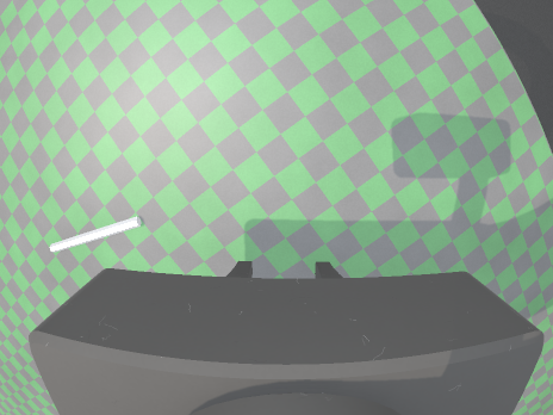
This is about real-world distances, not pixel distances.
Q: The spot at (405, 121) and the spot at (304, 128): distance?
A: approx 44 mm
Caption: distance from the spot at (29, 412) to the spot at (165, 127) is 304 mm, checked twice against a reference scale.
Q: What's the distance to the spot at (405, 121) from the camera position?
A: 129 mm.
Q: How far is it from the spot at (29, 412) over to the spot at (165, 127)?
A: Based on your figure, 304 mm.
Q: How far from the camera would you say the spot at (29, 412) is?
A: 203 mm.
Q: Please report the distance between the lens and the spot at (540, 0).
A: That's 699 mm.
